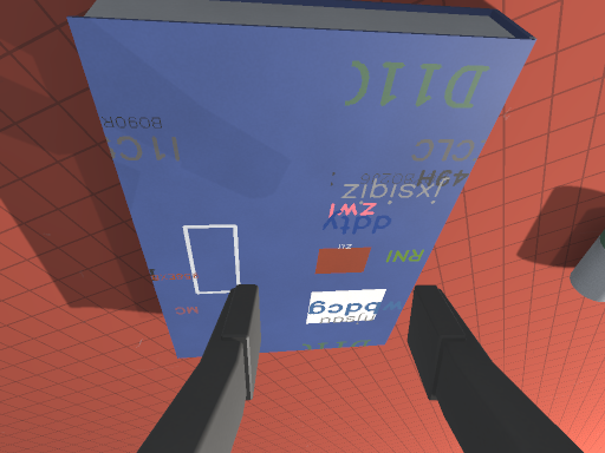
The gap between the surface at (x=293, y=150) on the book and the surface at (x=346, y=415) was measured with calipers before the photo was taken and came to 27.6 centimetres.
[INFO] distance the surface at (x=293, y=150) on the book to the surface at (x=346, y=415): 27.6 centimetres
